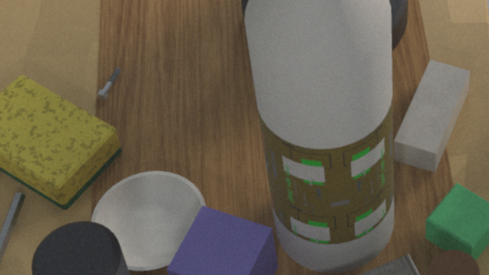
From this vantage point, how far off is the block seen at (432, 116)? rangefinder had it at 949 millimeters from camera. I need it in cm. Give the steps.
Distance from the camera = 94.9 cm, as given
No estimate is needed, so the answer is 94.9 cm.
